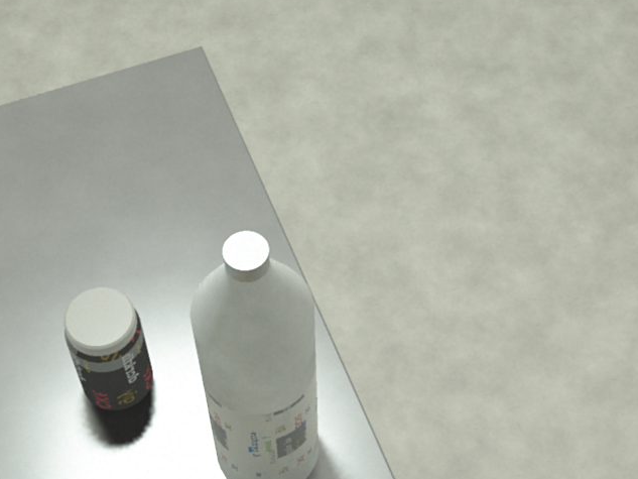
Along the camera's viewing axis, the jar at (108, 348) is 41.8 inches out.
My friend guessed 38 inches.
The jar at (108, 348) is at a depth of 41.8 inches.
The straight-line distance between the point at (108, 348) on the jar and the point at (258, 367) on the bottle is 7.6 inches.
